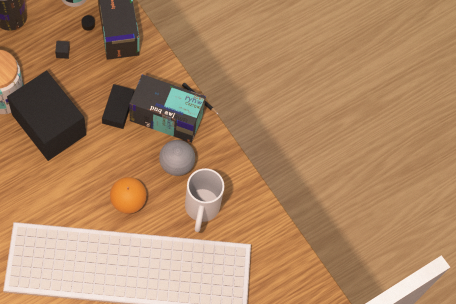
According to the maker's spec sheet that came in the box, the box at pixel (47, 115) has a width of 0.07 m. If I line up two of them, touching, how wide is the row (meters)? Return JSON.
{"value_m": 0.14}
